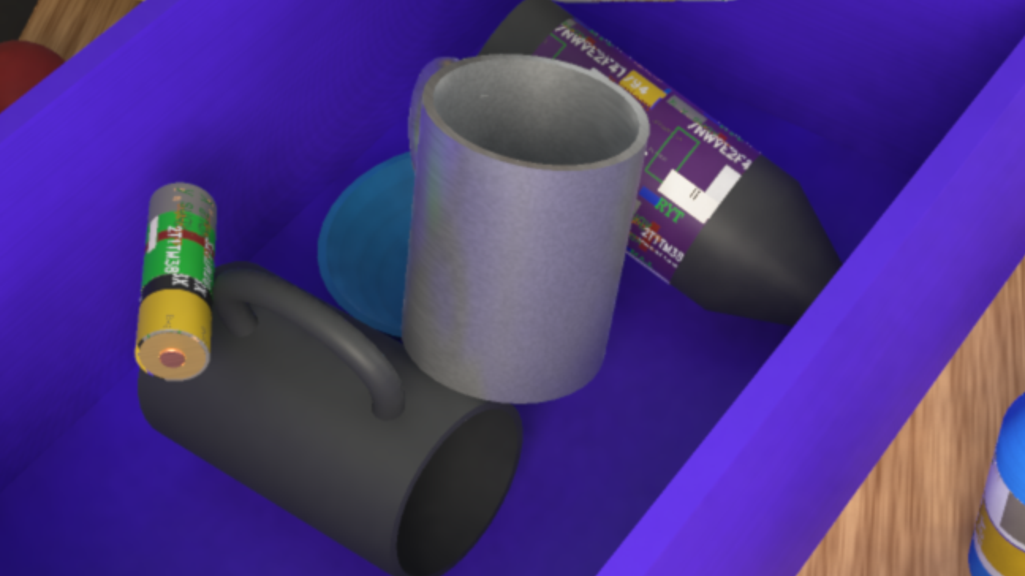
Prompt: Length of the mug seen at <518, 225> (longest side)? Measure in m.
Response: approximately 0.107 m

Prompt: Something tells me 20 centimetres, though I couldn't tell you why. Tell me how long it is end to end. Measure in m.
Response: approximately 0.107 m

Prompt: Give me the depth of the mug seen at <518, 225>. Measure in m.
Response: approximately 0.437 m

